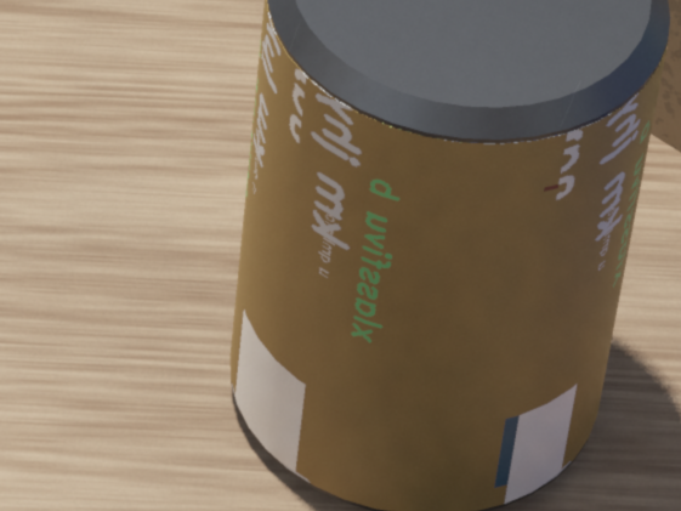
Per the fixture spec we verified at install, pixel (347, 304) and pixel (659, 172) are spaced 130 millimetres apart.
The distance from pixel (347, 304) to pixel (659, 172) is 130 millimetres.
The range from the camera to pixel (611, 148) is 720 millimetres.
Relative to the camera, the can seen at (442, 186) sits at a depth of 712 millimetres.
